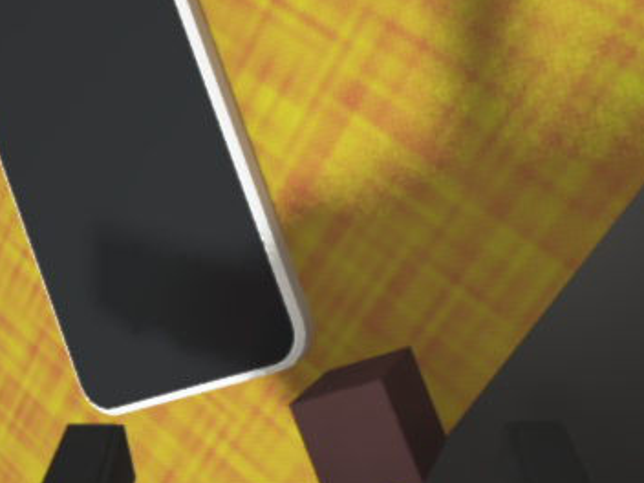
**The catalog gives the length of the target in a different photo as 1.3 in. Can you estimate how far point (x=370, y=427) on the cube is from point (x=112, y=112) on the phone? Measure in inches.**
3.8

